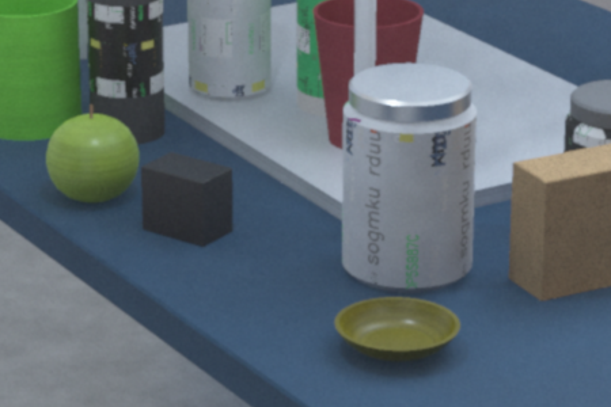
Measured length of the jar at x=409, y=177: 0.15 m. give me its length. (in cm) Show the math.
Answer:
Real span ~ 15.0 cm (from the question)
So the length is 15.0 cm.
